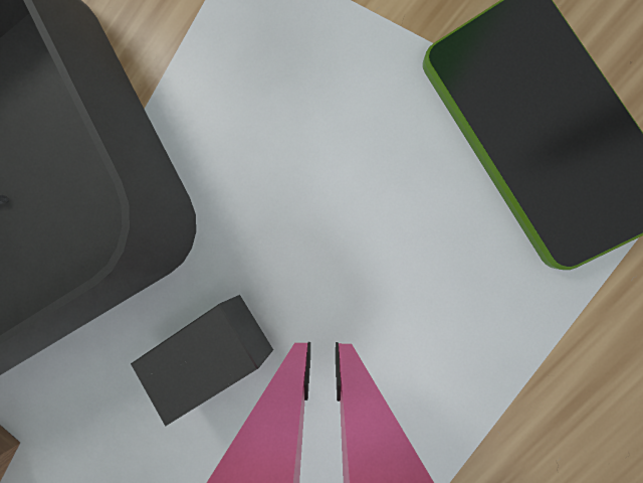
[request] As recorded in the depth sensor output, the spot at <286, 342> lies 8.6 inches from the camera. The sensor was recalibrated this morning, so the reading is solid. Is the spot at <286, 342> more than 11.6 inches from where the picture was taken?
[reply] Nope
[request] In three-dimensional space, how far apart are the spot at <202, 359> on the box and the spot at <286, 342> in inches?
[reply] Straight line: 2.5 inches.
